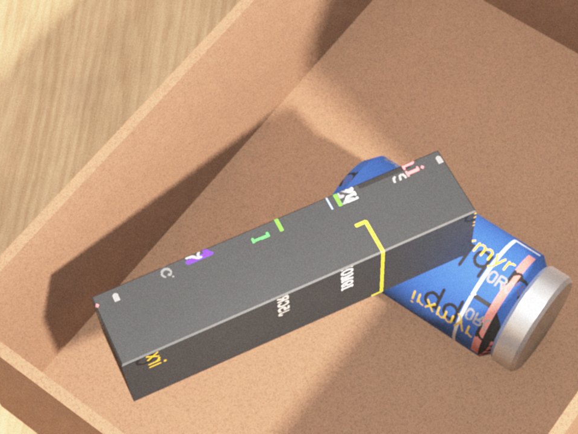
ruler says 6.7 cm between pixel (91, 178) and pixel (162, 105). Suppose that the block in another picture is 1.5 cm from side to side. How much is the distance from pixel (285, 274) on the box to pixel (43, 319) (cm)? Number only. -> 17.6
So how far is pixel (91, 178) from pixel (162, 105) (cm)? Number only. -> 6.7
